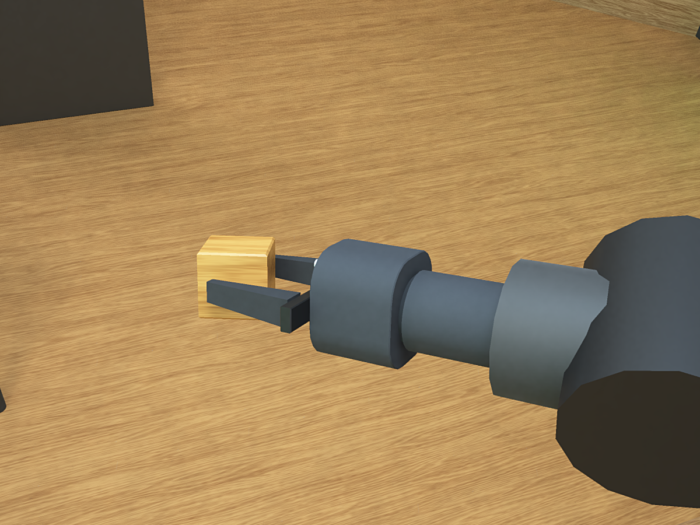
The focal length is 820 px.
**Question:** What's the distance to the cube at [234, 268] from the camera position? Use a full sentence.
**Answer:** In camera coordinates, the cube at [234, 268] has a depth of 426 millimetres.

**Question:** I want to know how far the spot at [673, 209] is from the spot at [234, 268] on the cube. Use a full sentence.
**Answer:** The spot at [234, 268] on the cube and the spot at [673, 209] are 1936 millimetres apart.

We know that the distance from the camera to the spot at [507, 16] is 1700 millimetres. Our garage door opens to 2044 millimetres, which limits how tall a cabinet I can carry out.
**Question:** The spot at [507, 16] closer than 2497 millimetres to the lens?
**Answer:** Yes.

